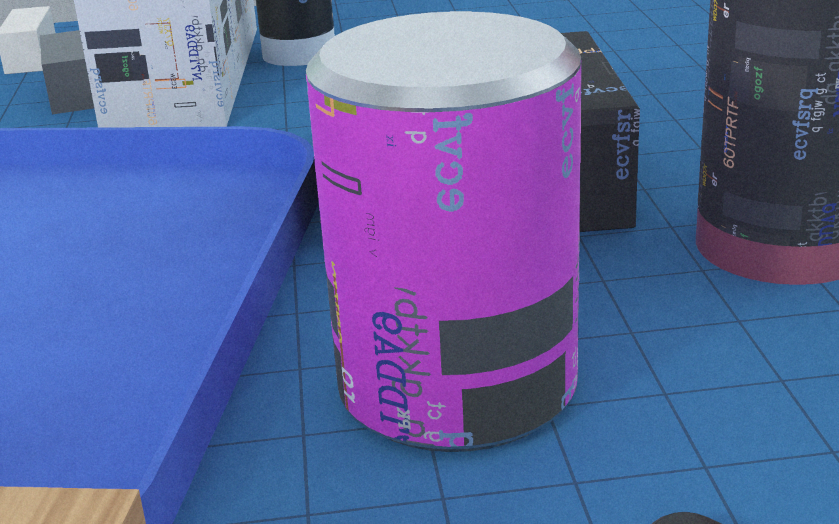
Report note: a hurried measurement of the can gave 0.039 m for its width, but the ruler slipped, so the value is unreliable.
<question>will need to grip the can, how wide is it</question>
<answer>0.071 m</answer>
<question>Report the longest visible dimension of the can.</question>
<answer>0.126 m</answer>
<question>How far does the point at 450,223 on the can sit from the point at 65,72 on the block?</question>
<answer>0.369 m</answer>
